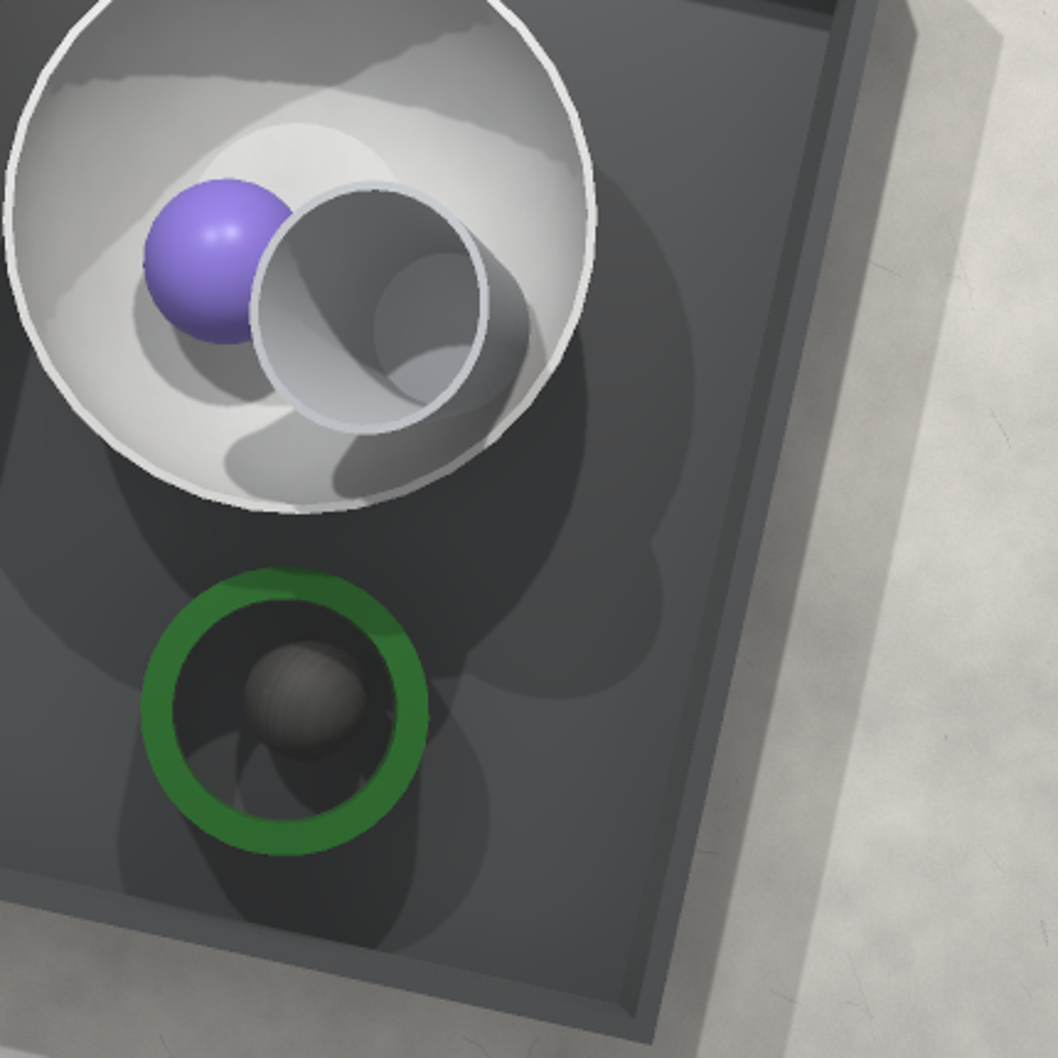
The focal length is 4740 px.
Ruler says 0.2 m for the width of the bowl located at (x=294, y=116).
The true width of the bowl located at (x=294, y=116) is 0.2 m.
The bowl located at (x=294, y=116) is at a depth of 1.7 m.
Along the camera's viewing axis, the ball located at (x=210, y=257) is 1.6 m out.
